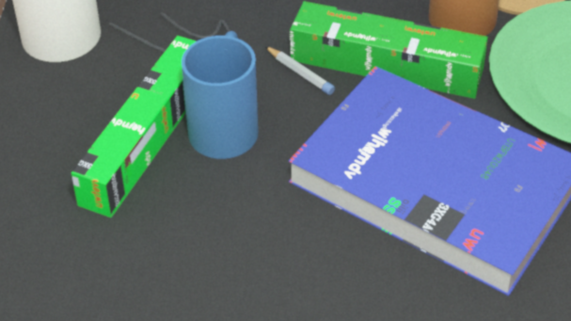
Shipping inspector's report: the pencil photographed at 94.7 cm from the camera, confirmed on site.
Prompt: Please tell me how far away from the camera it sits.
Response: 94.7 cm.

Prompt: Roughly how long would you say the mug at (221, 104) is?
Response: About 9.4 cm.

